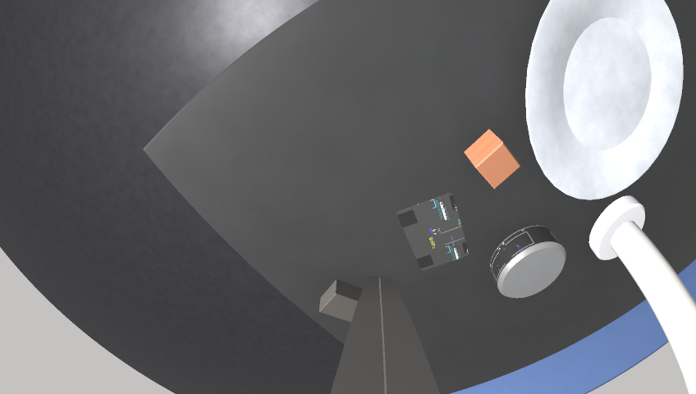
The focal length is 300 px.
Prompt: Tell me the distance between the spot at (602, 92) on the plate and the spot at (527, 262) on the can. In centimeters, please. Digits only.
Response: 18

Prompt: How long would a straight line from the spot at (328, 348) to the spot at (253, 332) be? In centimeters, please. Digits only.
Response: 58.2

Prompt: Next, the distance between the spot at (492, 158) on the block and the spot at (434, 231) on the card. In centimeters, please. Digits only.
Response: 10

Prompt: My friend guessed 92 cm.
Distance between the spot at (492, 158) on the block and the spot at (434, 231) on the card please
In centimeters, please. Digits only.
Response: 10

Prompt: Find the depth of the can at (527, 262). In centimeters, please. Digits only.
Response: 25.5

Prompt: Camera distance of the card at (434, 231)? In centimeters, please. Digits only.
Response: 27.8

